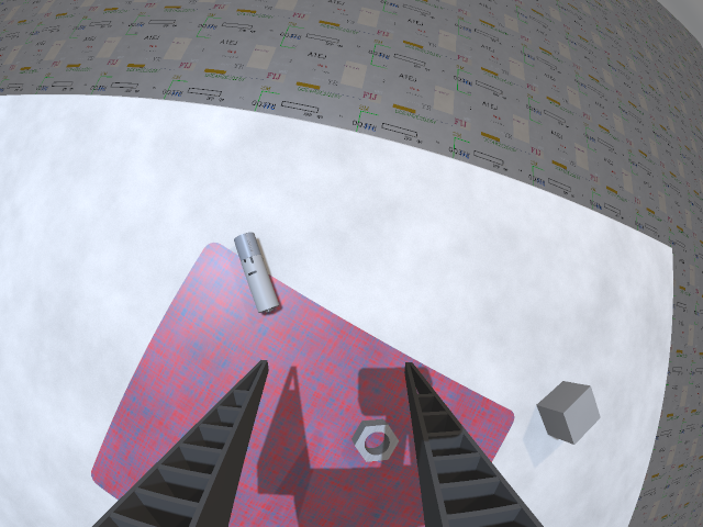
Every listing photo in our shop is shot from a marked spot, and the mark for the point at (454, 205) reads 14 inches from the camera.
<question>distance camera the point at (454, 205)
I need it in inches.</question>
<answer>14 inches</answer>
